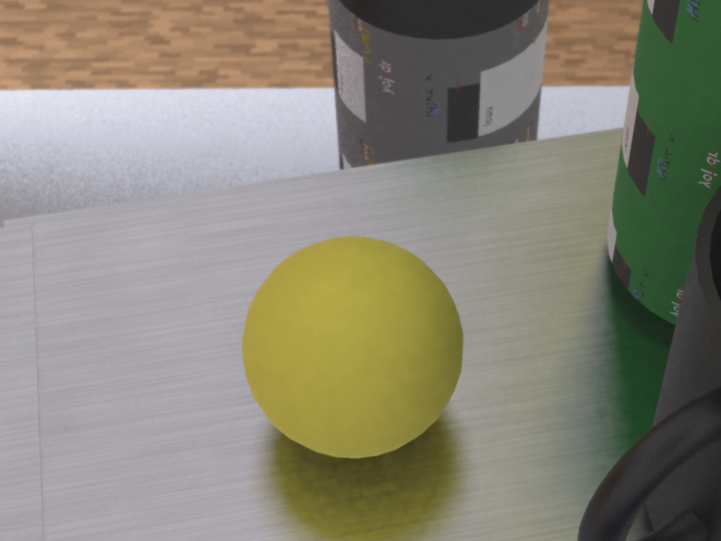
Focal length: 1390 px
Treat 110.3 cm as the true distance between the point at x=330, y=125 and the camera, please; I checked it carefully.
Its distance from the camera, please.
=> 110.3 cm
